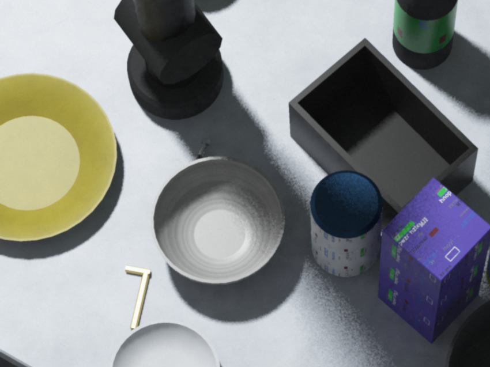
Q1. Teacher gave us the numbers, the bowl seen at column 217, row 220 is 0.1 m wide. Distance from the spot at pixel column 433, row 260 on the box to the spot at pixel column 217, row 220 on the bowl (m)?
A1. 0.23

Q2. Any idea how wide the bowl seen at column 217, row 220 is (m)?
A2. 0.1

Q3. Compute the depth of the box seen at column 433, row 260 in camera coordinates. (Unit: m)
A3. 1.45

